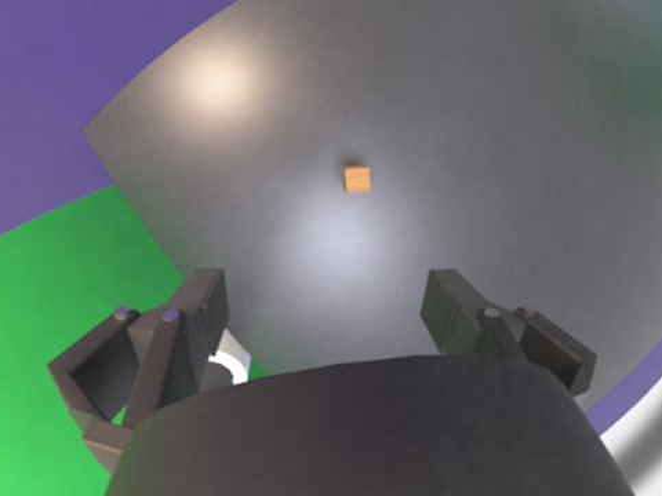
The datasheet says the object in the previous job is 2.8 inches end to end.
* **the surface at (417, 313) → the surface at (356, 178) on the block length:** 8 inches
